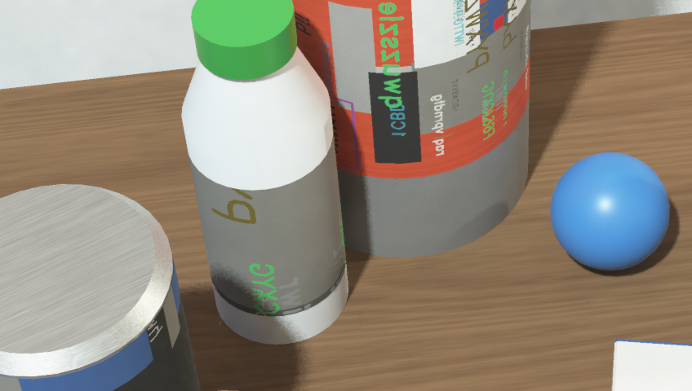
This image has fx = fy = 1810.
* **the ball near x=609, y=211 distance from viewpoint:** 59 centimetres.
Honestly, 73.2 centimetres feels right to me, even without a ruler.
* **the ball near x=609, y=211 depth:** 59 centimetres.
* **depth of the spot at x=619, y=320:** 60.3 centimetres.
